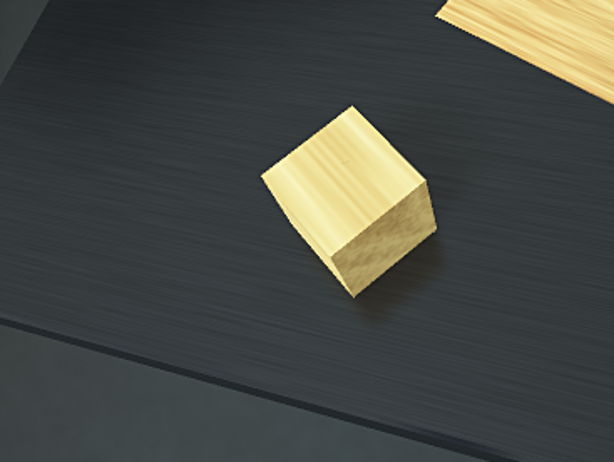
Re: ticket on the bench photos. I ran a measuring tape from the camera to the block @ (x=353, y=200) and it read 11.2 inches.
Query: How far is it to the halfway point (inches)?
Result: That comes to 5.6 inches.
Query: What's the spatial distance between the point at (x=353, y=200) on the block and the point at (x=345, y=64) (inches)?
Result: It comes to 4.3 inches.
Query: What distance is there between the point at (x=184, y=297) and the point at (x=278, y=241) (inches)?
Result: Straight line: 1.8 inches.
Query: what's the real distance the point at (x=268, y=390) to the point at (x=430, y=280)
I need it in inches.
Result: 3.1 inches
